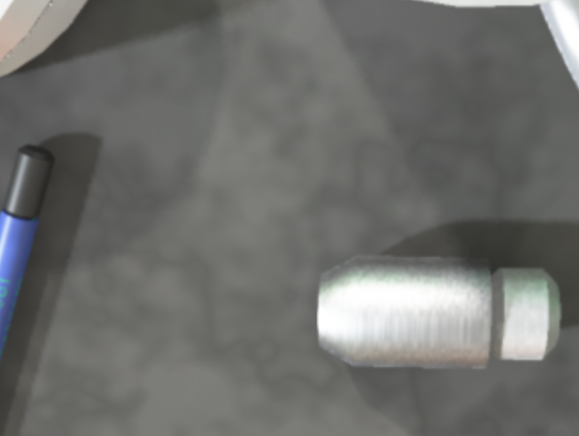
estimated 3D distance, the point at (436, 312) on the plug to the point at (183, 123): 0.064 metres
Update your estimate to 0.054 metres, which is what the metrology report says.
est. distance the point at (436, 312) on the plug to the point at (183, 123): 0.054 metres
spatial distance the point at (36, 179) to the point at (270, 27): 0.047 metres
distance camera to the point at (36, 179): 0.188 metres
